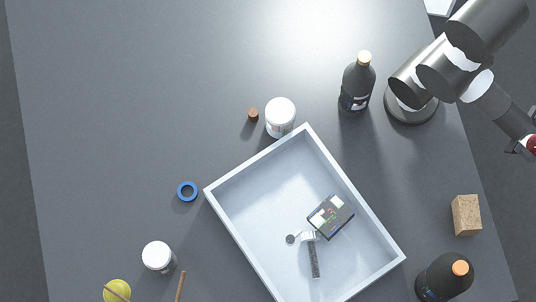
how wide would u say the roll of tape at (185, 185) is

Approx. 0.05 meters

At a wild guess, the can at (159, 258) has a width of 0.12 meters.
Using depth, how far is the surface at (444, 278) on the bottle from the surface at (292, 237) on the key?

Approx. 0.42 meters

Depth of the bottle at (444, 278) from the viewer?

Approx. 1.62 meters

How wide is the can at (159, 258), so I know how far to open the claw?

Approx. 0.06 meters

